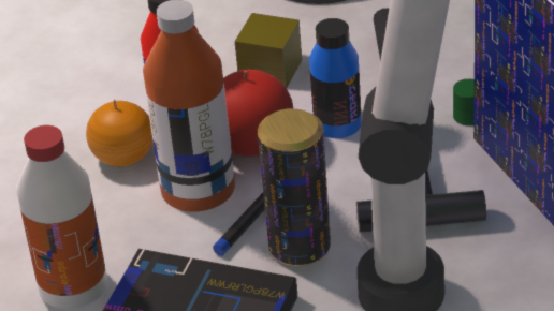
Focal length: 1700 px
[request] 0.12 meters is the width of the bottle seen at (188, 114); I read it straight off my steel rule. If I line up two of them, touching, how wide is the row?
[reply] 0.24 meters
